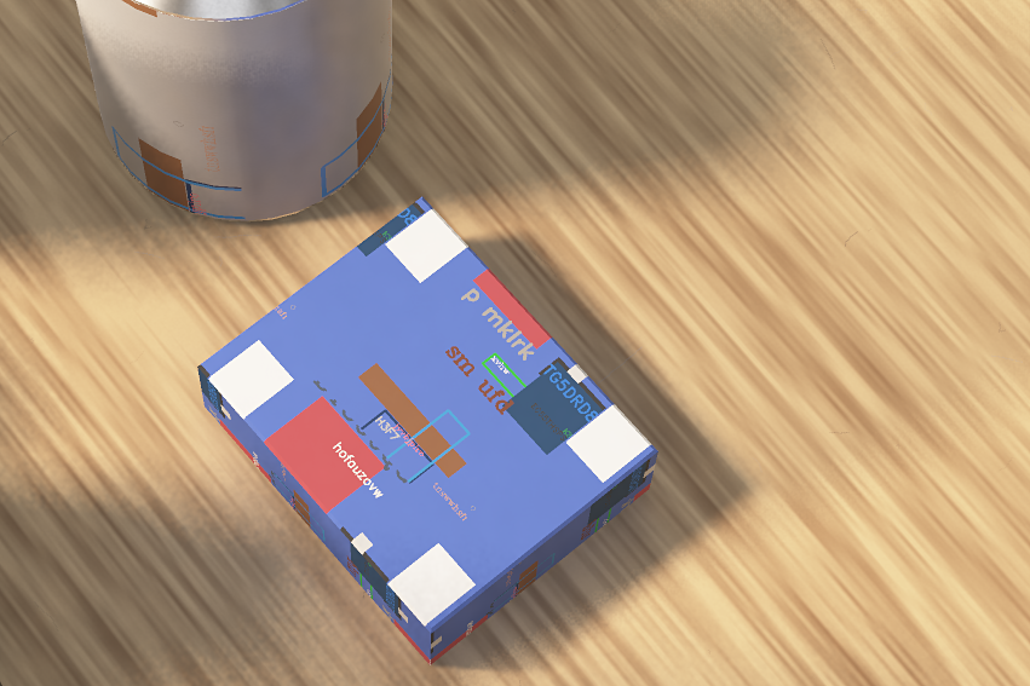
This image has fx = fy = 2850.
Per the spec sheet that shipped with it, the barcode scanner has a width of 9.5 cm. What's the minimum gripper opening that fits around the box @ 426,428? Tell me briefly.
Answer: In reality, the box @ 426,428 is 8.9 cm wide.
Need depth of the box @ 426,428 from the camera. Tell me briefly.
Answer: Relative to the camera, the box @ 426,428 sits at a depth of 66.3 cm.
